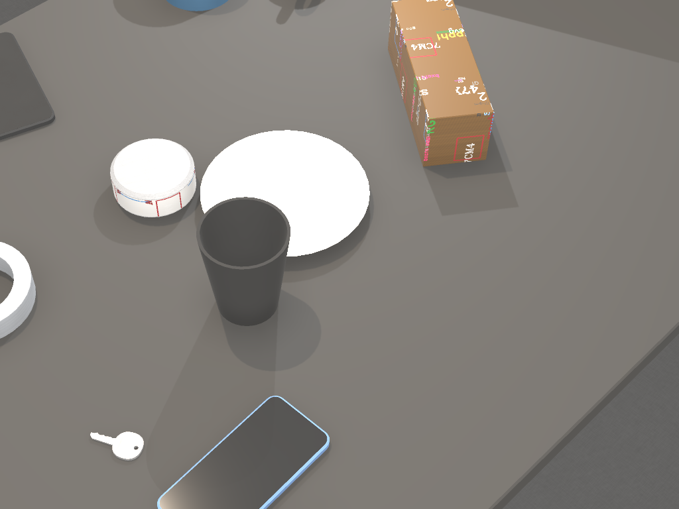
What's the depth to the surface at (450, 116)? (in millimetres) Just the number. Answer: 1165
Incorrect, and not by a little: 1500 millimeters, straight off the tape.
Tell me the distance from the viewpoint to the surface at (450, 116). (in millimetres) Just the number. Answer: 1500
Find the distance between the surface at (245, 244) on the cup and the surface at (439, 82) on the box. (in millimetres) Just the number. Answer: 362
